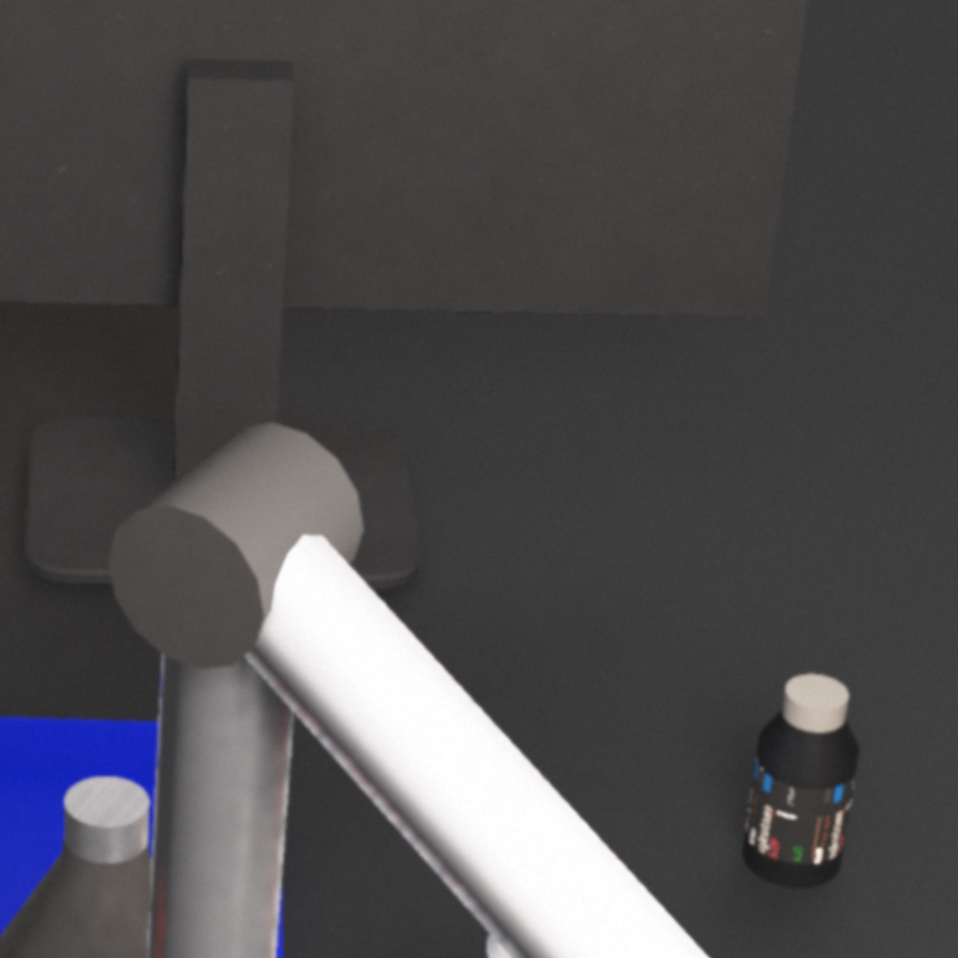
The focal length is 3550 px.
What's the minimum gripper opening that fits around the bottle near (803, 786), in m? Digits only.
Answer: 0.05
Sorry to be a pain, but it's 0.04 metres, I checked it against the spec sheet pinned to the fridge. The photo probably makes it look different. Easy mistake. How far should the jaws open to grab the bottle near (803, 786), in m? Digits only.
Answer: 0.04
